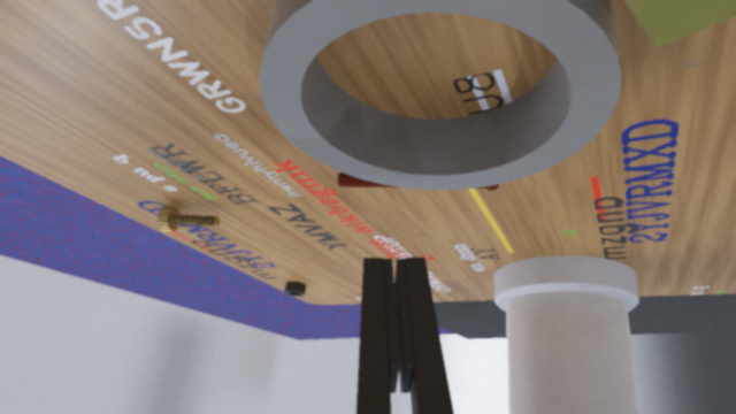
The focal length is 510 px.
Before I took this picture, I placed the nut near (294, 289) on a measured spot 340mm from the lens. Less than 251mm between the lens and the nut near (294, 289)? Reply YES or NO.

NO

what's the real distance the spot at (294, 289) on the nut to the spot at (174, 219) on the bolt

121mm

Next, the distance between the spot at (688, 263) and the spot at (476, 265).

102mm

